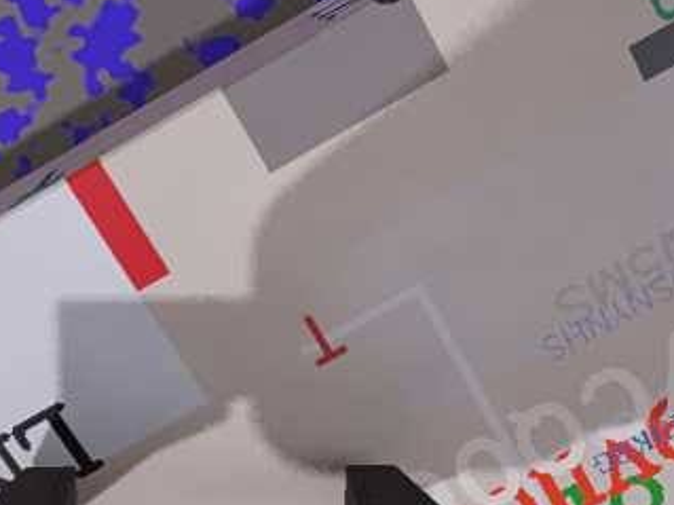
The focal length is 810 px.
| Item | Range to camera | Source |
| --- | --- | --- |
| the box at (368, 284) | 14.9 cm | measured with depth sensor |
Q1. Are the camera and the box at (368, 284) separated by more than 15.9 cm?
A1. no

